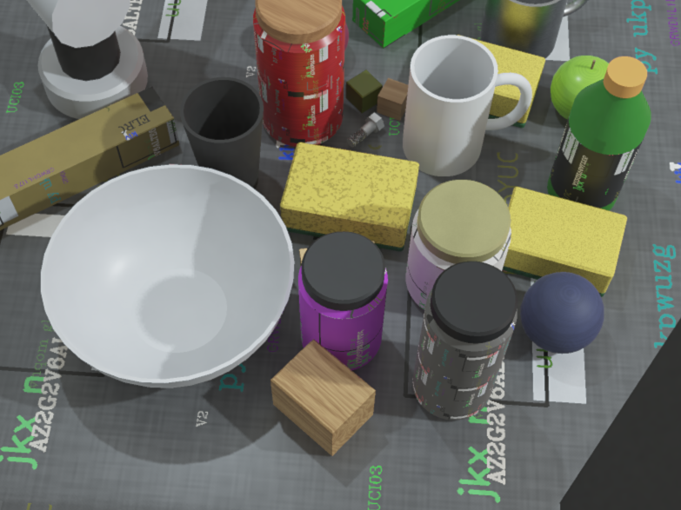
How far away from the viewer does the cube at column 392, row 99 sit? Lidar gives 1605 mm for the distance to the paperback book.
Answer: 936 mm
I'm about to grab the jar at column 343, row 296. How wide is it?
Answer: 63 mm
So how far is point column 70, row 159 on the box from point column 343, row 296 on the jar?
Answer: 304 mm
